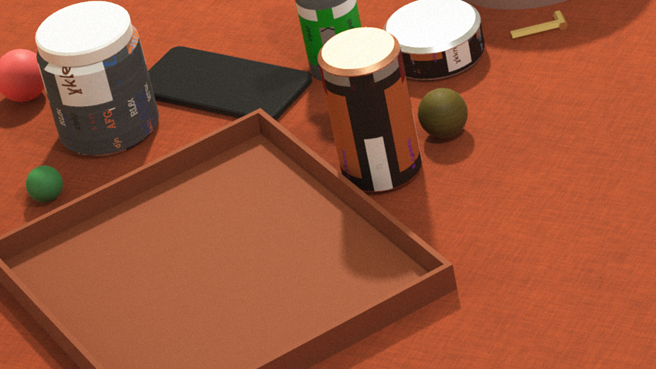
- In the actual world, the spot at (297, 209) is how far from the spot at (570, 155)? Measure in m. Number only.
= 0.22
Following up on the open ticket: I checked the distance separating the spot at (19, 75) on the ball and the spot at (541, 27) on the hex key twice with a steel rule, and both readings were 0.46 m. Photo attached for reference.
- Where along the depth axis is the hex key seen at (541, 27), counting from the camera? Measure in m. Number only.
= 2.27
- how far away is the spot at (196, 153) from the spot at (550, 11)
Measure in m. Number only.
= 0.35
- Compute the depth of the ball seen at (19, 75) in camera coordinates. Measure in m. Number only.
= 2.3
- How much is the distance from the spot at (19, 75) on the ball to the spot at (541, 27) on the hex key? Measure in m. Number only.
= 0.46
